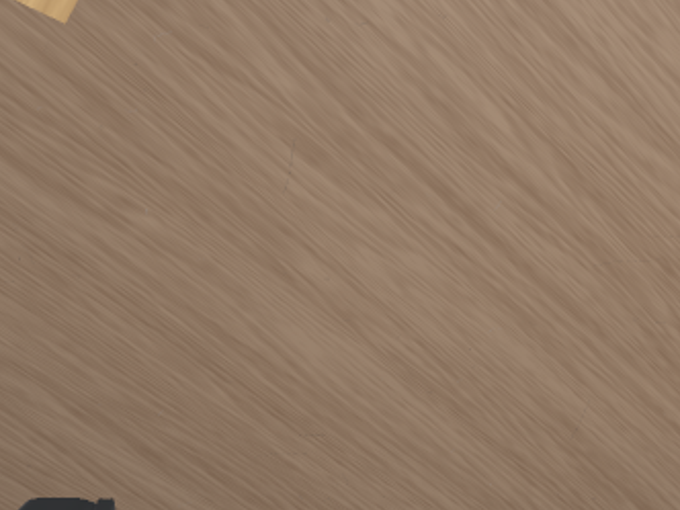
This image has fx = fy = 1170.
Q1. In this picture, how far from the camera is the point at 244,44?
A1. 17.8 inches

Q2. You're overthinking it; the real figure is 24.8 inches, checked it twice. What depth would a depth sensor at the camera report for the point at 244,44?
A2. 24.8 inches

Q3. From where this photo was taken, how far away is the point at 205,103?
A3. 25.9 inches

